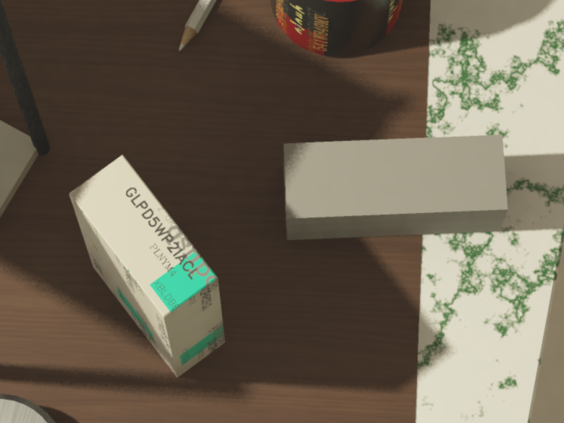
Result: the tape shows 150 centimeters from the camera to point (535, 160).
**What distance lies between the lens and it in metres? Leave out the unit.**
1.5

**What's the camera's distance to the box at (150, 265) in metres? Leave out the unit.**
1.3

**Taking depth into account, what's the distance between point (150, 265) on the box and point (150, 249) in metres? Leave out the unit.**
0.01

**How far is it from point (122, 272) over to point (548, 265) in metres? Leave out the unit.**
0.3

